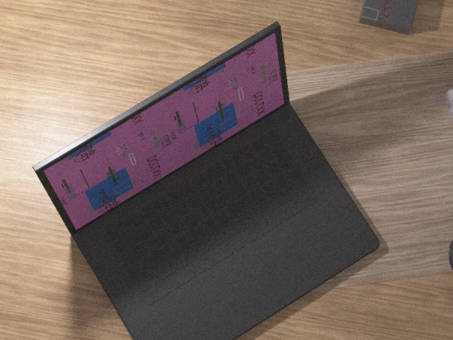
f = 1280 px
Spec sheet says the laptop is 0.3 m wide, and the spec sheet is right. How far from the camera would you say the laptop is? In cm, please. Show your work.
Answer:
Real size ≈ 30.0 cm, as given
Edge pixels: (96, 276), (317, 145)
Size in the image = √((317 − 96)² + (276 − 145)²) = 257 px
Depth = focal length × real size ÷ size in the image = 1280 × 30.0 ÷ 257 = 149.4 cm
